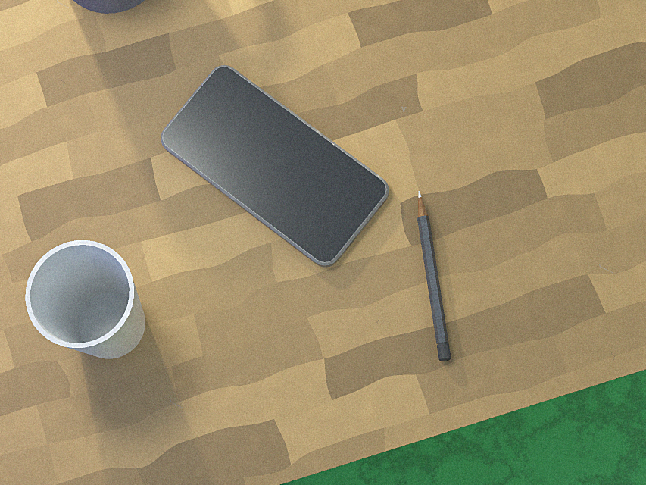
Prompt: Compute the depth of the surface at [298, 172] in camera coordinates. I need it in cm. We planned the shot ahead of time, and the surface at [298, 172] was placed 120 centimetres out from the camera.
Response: 120 centimetres

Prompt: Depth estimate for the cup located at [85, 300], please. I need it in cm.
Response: roughly 119 centimetres

